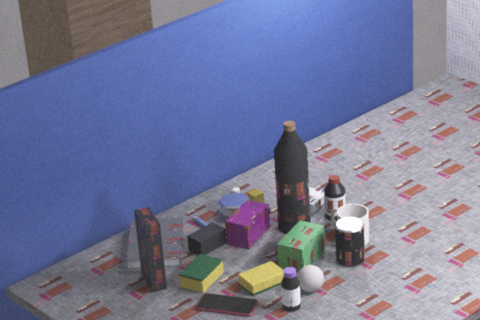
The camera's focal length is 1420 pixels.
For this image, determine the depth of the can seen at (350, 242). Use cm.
360
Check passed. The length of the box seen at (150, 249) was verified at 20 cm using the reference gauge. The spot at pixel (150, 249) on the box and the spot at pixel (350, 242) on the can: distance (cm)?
47
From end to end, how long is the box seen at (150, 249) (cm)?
20
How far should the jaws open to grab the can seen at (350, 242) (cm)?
7
